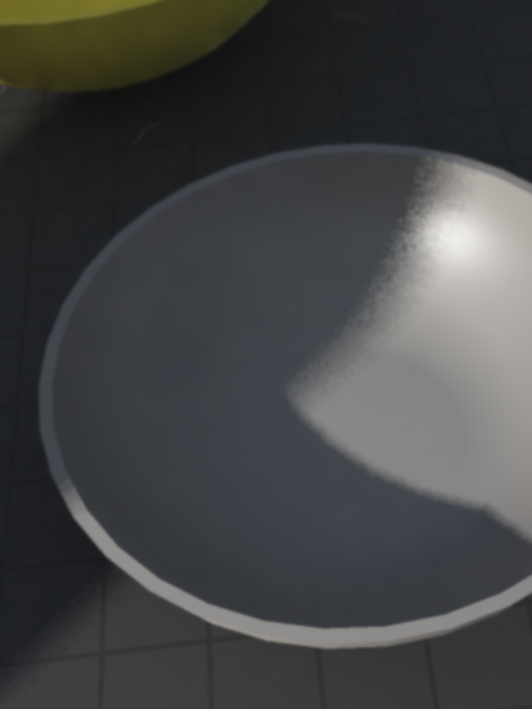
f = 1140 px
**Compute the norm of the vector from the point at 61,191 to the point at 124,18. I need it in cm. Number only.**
6.2

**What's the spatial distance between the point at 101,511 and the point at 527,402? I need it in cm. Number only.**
10.8

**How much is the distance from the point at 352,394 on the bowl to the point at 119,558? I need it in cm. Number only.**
8.6

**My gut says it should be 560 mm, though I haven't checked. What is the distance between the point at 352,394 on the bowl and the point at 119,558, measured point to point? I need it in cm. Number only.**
8.6

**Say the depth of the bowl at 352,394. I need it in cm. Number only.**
29.2

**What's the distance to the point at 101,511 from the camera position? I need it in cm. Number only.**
24.7

